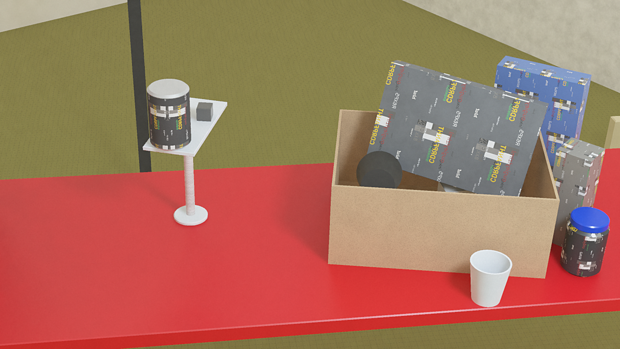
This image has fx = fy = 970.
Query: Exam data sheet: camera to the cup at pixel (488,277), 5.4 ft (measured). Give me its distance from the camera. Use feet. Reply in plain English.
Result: The distance between the lens and the cup at pixel (488,277) is 5.4 ft.
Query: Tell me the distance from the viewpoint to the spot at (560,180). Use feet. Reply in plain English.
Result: The distance between the lens and the spot at (560,180) is 5.9 ft.
